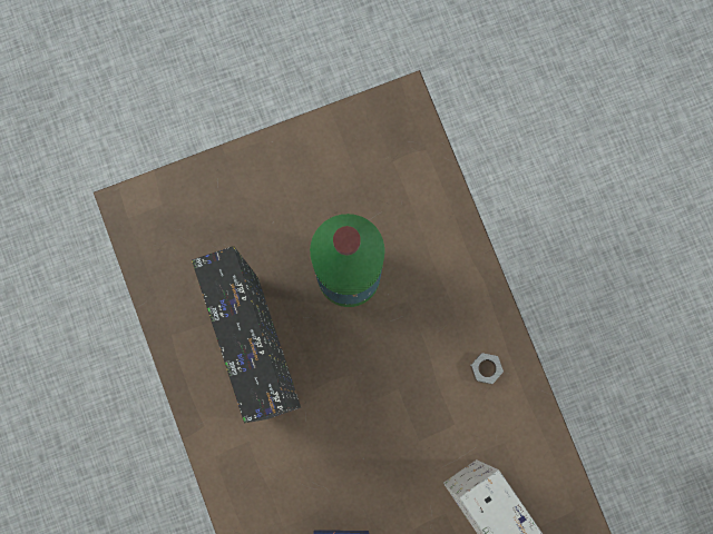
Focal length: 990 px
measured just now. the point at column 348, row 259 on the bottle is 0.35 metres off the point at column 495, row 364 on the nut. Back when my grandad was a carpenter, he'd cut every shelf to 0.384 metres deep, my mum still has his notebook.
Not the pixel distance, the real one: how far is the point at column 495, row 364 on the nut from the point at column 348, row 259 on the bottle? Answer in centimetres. 35 centimeters
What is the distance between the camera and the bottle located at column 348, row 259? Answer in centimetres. 112 centimeters
